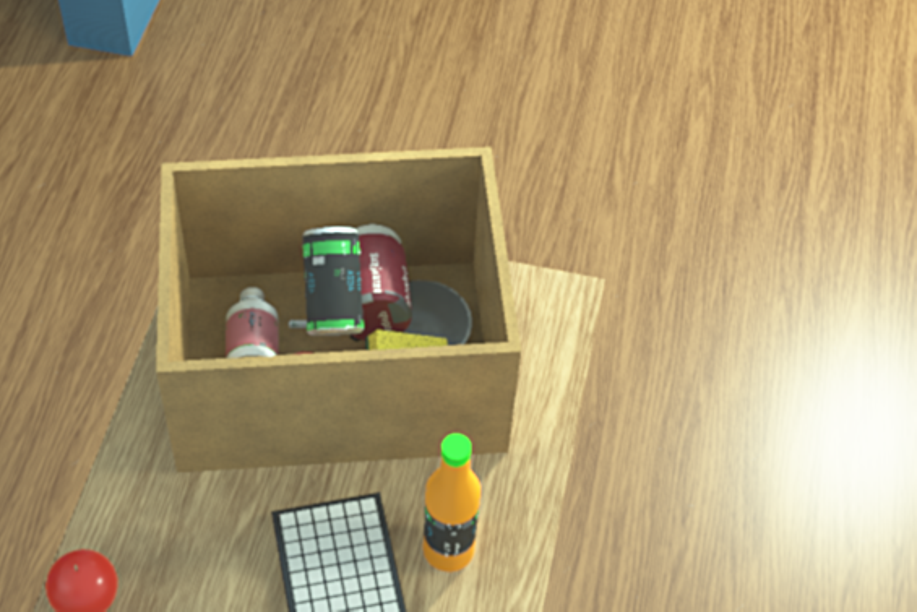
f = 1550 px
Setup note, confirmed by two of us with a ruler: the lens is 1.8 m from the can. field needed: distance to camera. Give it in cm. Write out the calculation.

Depth: about 180.0 cm (as stated)
No estimate is needed, so the answer is 180.0 cm.
